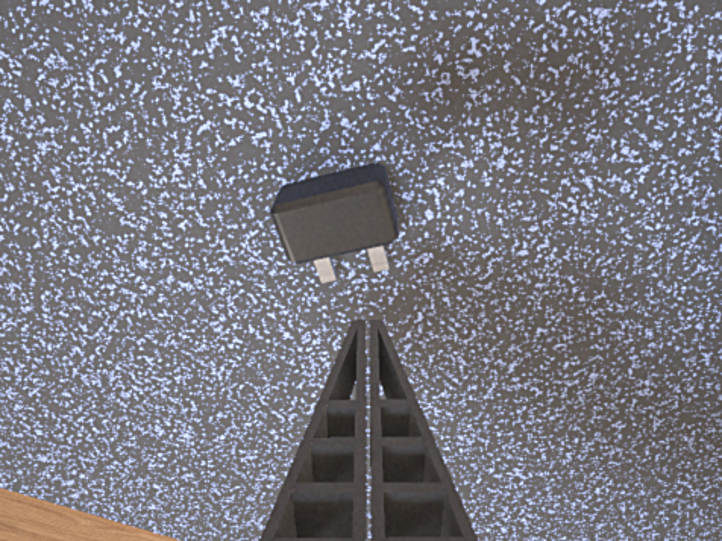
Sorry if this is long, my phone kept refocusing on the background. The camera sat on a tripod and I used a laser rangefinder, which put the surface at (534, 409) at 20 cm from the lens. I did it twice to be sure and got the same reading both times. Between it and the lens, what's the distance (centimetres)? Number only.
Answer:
20
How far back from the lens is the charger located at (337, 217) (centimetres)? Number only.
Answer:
14
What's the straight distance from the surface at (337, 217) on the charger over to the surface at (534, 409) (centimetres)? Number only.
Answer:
11
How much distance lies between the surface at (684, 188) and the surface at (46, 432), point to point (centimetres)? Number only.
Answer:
24
